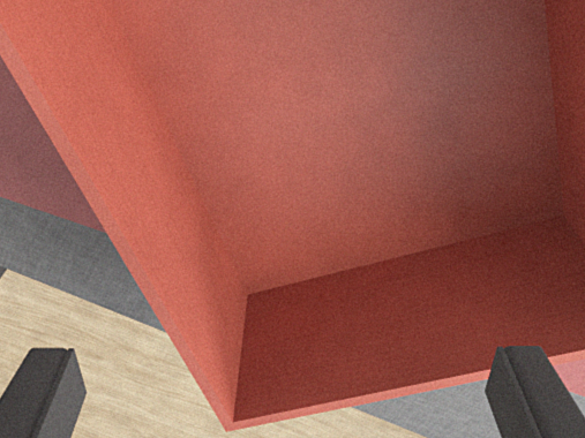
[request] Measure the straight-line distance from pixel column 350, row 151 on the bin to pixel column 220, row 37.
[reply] around 7.7 cm
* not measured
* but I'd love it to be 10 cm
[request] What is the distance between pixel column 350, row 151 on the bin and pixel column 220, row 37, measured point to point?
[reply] around 7.7 cm
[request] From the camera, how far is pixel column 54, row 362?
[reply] around 9.4 cm
